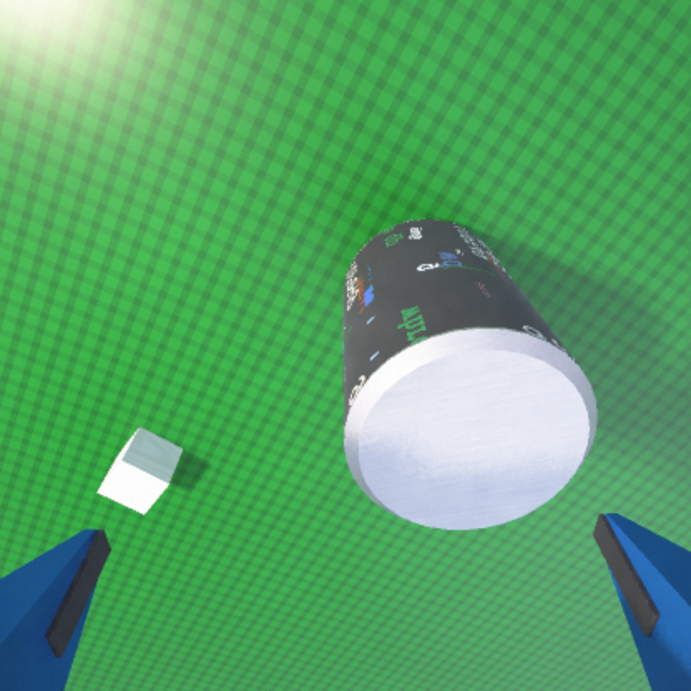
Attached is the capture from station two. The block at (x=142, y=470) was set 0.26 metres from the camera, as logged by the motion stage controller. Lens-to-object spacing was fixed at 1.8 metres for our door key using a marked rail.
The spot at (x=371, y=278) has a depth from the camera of 0.19 metres.
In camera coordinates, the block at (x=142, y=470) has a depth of 0.26 metres.
